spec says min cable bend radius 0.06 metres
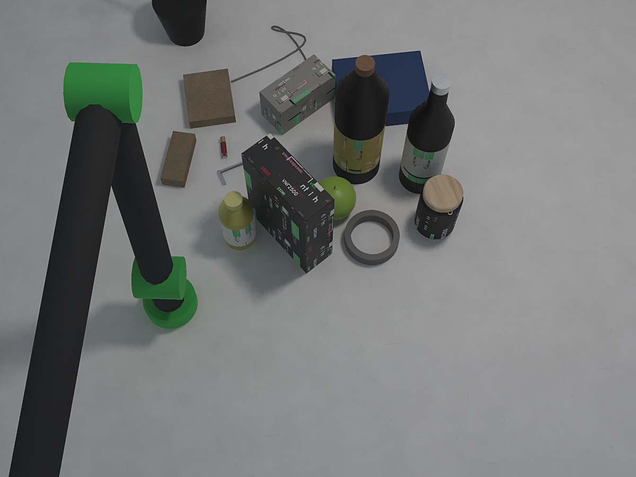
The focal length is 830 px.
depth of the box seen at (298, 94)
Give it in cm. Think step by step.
True size ≈ 9.3 cm
Edge pixels: (284, 74), (311, 113)
Size in the image = sqrt((311 - 284)^2 + (113 - 74)^2) = 47 px
Depth = focal length * true size / size in the image = 830 * 9.3 / 47 = 164.2 cm
